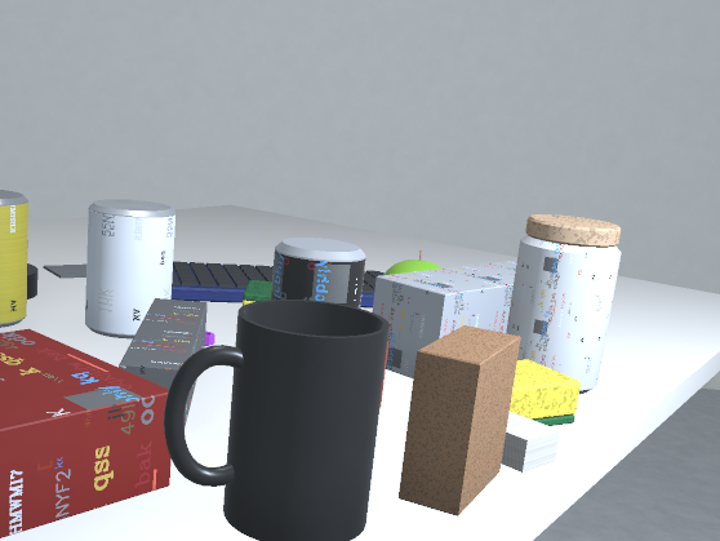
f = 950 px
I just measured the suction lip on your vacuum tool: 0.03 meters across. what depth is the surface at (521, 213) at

3.991 meters

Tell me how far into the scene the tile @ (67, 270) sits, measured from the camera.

1.02 meters

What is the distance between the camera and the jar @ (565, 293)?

0.748 meters

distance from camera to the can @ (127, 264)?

0.778 meters

